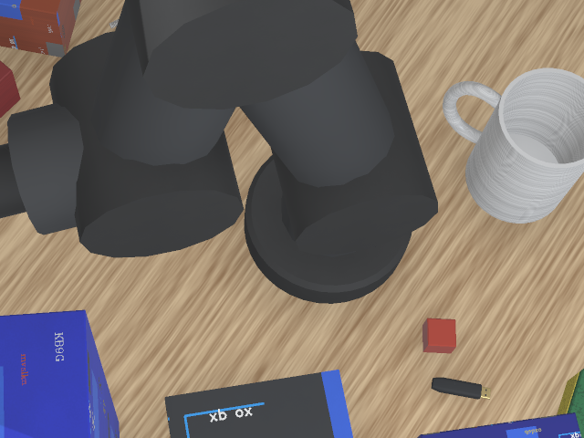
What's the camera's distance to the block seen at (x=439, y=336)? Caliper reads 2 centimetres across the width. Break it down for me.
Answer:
Physical size ≈ 2.0 cm (given)
Opposite edges: (422, 335), (455, 335)
Size in the image = 455 − 422 = 33 px
Focal length ≈ 1160 px
Depth = focal length × physical size / size in the image = 1160 × 2.0 / 33 = 70.3 cm
